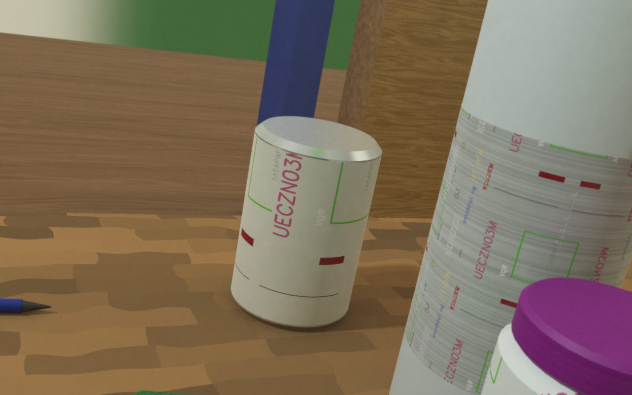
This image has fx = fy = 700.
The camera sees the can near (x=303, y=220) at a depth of 38 cm.
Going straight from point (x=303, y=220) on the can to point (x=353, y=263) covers 4.8 cm.
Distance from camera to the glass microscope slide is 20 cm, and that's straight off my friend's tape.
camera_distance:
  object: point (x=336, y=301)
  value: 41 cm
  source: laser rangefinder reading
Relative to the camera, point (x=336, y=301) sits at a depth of 41 cm.
